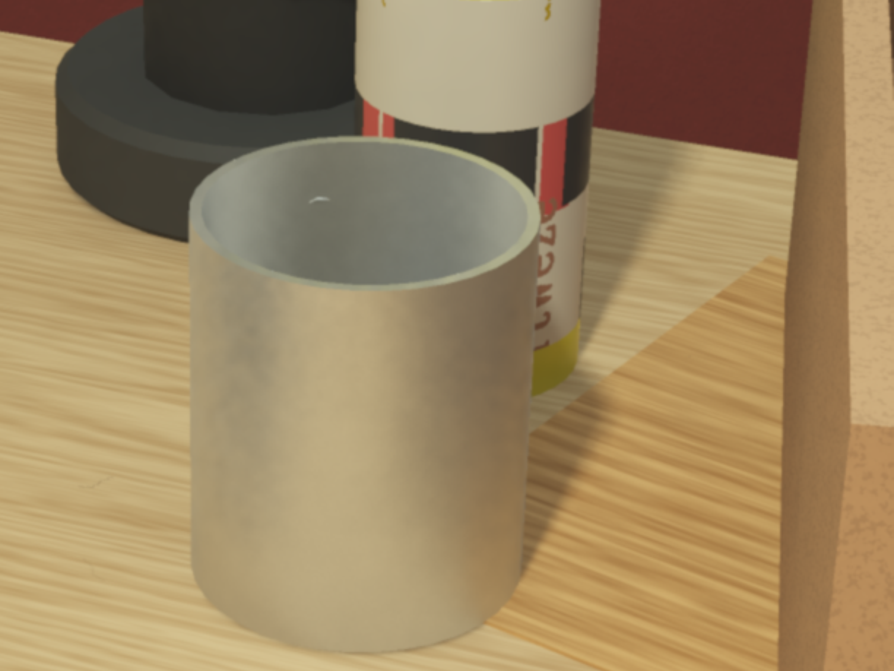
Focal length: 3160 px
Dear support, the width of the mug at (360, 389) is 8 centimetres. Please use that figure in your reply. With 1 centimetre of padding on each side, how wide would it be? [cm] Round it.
10

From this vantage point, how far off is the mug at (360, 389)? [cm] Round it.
71

